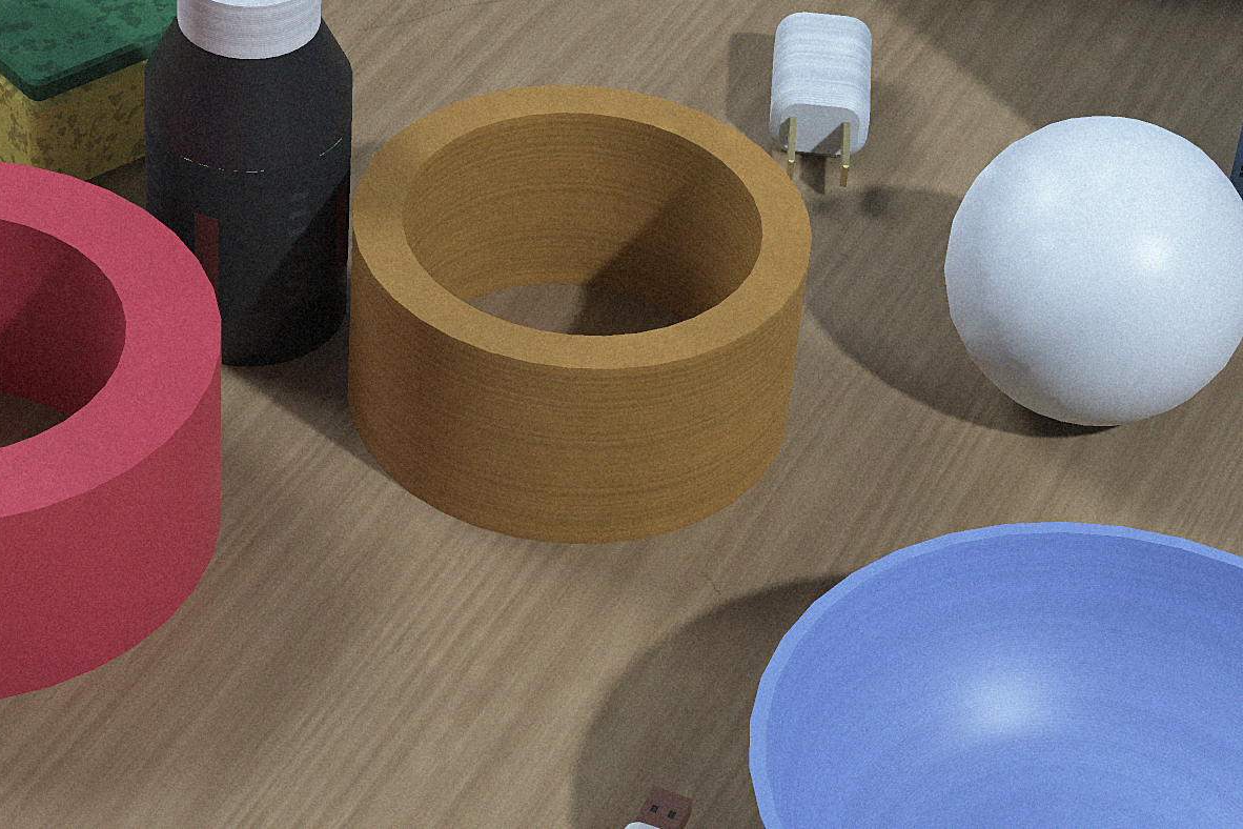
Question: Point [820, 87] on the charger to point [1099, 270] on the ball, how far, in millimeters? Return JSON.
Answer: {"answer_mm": 124}

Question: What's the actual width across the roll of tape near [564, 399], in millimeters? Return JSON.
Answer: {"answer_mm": 94}

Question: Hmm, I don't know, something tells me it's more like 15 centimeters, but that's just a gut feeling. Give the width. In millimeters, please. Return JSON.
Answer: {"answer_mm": 94}

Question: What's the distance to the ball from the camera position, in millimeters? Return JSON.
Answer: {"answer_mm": 727}

